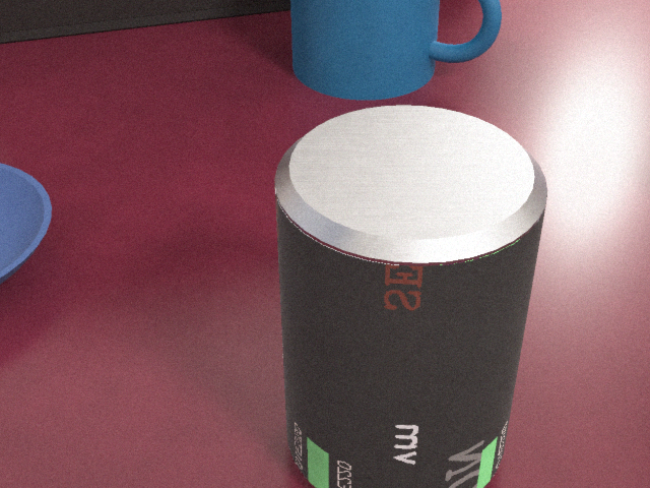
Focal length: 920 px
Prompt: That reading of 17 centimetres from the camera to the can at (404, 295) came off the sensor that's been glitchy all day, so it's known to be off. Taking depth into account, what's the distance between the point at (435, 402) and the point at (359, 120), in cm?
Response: 8

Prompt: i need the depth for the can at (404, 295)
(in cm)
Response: 23

